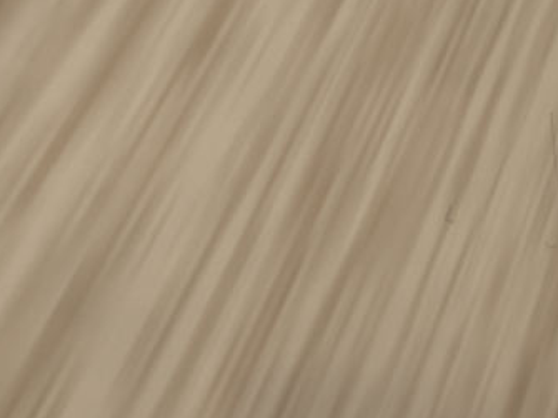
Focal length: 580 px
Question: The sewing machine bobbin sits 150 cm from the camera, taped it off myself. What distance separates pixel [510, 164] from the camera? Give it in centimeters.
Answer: 14.6 cm

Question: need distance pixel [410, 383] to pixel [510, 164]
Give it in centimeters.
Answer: 6.3 cm

